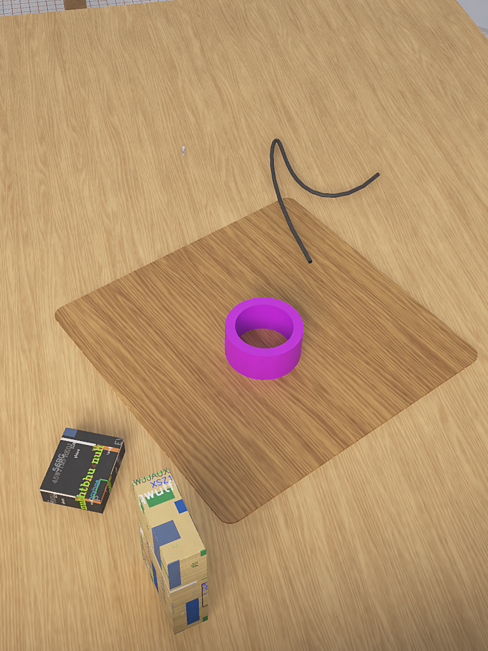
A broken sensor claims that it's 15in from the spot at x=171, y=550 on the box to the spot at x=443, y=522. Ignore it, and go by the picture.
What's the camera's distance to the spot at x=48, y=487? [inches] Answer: 37.6in
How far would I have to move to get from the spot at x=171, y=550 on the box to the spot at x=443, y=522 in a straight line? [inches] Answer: 14.1in
